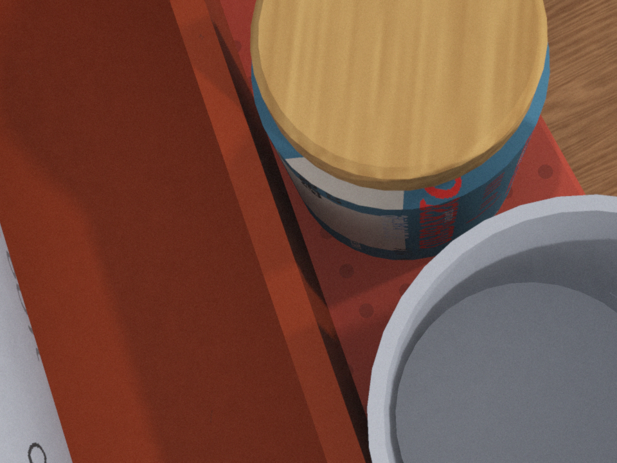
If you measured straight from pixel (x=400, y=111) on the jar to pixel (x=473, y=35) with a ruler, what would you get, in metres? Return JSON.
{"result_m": 0.022}

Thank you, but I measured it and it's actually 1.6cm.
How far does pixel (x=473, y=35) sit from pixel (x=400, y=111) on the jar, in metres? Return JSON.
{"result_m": 0.016}

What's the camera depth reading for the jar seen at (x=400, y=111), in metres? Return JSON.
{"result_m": 0.154}

